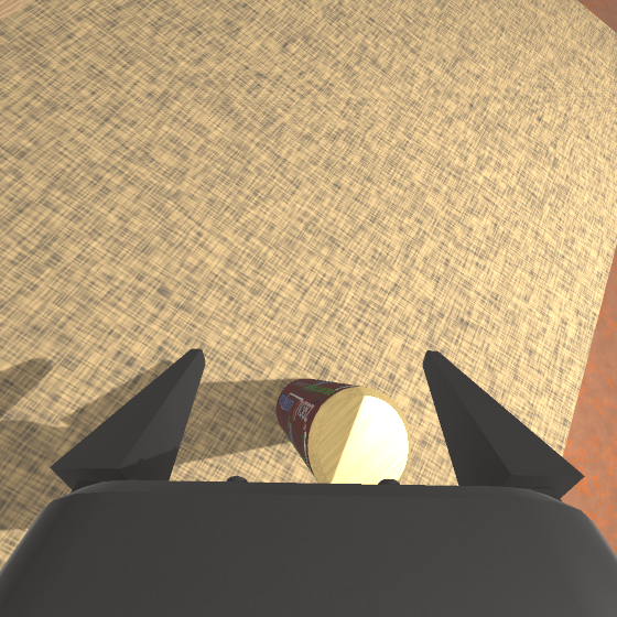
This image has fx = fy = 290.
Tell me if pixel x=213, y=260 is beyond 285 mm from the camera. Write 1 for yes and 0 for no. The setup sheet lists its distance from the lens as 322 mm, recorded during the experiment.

1.

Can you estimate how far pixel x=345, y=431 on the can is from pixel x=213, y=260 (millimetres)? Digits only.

240

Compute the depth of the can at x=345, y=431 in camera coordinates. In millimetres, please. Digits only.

159

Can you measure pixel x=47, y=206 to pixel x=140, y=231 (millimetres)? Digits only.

90

